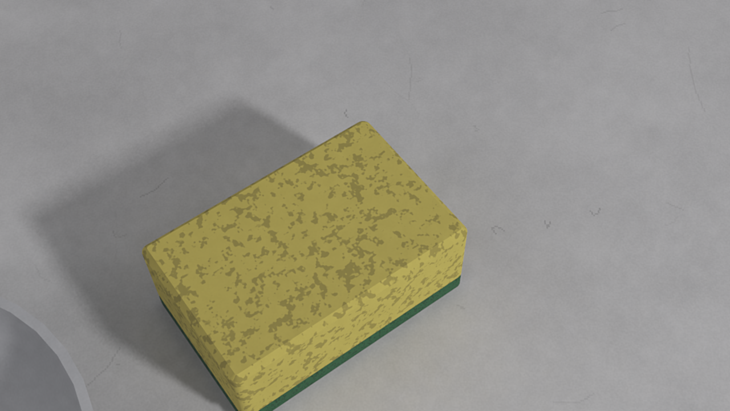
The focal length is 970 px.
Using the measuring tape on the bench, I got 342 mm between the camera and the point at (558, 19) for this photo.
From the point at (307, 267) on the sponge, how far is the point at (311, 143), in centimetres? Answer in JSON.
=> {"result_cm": 7}
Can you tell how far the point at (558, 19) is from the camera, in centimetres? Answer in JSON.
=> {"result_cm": 34.2}
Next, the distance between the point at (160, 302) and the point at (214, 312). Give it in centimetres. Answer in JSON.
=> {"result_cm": 4.2}
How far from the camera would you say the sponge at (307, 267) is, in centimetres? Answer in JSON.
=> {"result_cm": 25.3}
